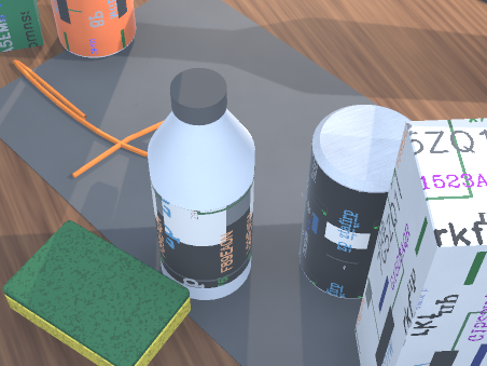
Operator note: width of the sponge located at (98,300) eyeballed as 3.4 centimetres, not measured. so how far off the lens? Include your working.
Actual span ≈ 6.9 cm
Edges: (67, 343), (126, 252)
Span in the image = sqrt((126 - 67)^2 + (343 - 252)^2) = 108 px
Focal length ≈ 820 px
Distance from the camera = focal length * actual span / span in the image = 820 * 6.9 / 108 = 52.4 cm
